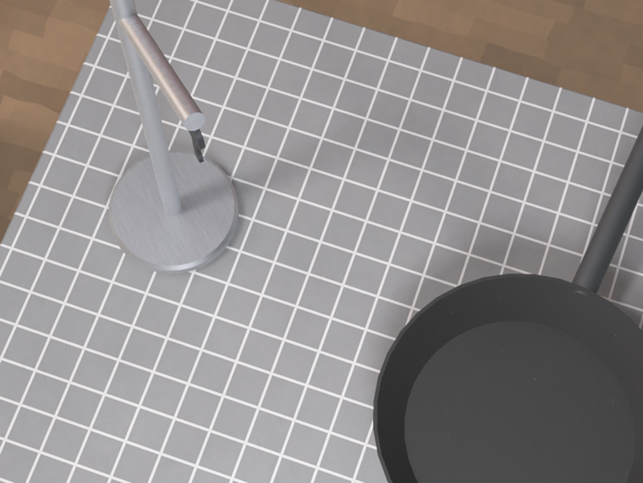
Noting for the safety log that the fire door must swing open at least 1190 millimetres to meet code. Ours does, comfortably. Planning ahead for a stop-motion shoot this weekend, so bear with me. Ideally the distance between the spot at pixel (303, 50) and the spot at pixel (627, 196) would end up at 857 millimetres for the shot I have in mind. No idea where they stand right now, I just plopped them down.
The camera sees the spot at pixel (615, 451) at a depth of 1144 millimetres.
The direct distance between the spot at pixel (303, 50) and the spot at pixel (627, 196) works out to 319 millimetres.
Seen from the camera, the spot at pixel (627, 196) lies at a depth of 1163 millimetres.
